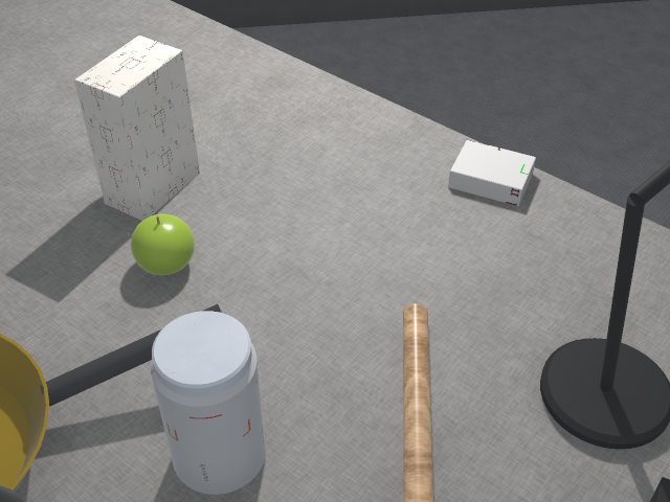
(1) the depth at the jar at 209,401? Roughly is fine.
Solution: Approximately 65 centimeters.
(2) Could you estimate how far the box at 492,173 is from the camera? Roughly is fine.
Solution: Approximately 101 centimeters.
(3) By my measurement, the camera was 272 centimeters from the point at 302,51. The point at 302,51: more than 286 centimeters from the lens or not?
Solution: No.
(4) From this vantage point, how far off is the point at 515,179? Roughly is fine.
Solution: Approximately 91 centimeters.
